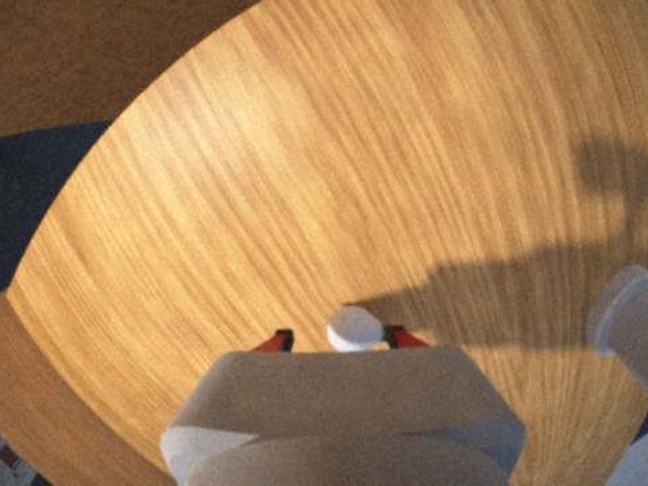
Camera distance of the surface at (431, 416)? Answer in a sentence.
The depth at the surface at (431, 416) is 2 inches.
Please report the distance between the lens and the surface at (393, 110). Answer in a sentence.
Measured from the camera, the surface at (393, 110) is 5.9 inches away.
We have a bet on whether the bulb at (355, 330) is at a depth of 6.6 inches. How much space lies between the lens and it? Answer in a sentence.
In camera coordinates, the bulb at (355, 330) has a depth of 6.8 inches.
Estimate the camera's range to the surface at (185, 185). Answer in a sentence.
The surface at (185, 185) sits 7.1 inches from the camera.
